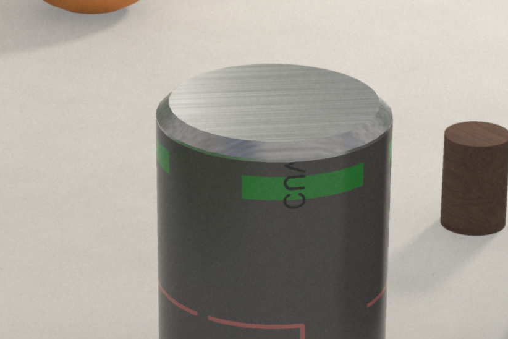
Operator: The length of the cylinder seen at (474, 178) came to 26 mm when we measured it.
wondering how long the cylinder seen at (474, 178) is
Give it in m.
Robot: 0.026 metres
